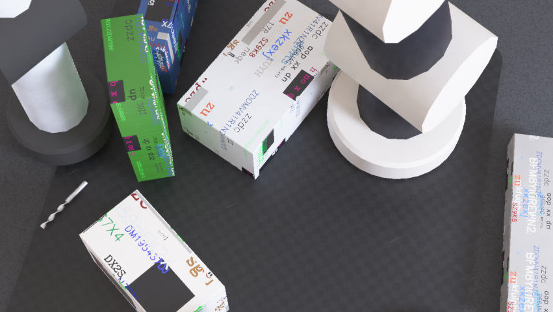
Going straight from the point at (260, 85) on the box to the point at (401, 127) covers 147 millimeters.
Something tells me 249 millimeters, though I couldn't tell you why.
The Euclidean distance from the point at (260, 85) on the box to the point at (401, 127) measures 147 millimeters.
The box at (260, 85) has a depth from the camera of 969 millimeters.
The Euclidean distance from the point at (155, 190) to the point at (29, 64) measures 215 millimeters.
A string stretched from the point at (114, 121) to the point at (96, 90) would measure 40 millimeters.
